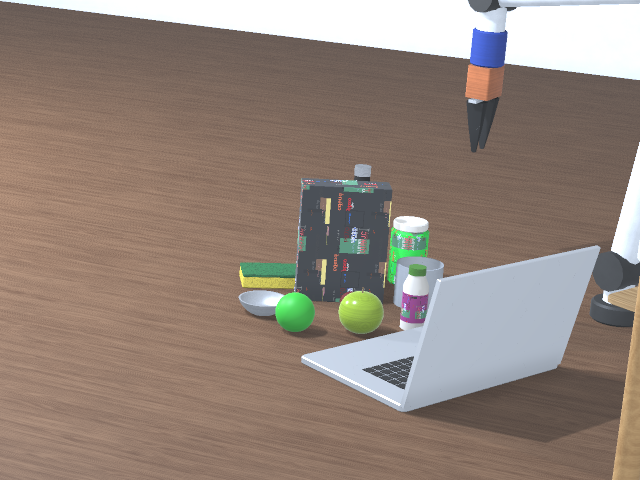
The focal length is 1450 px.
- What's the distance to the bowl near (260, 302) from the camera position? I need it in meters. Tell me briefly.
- Estimated at 2.56m.
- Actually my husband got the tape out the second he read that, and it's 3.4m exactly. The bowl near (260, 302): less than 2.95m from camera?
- nope
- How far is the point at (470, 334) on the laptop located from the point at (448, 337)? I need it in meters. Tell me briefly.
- It comes to 0.06m.
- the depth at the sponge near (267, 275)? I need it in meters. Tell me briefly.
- That's 3.53m.
